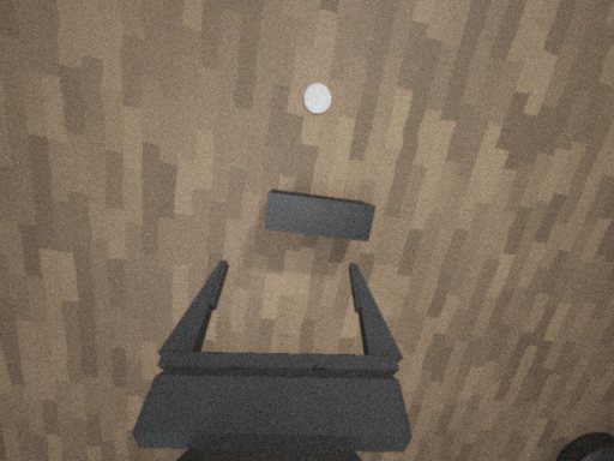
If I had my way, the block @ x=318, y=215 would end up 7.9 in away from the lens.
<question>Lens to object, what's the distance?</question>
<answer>approximately 6.9 in</answer>
